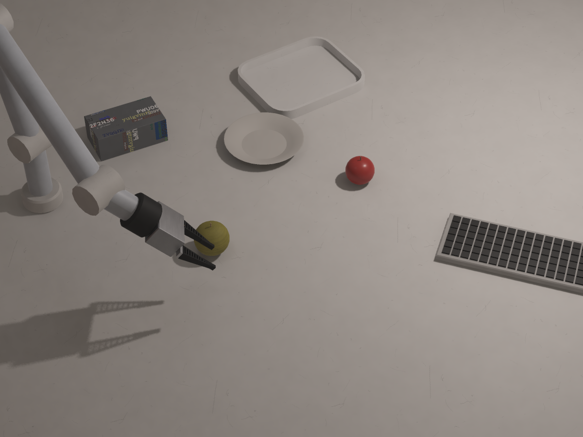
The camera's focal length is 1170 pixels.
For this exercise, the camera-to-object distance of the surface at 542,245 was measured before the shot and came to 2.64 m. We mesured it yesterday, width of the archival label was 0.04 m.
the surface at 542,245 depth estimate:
2.64 m
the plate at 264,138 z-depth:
2.92 m
